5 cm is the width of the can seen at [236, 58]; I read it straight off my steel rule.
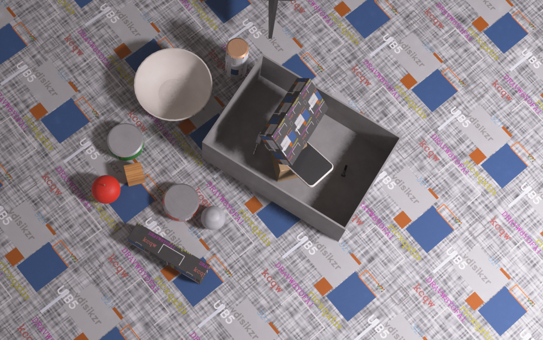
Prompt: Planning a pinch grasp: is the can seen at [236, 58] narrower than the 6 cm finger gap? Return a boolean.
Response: True

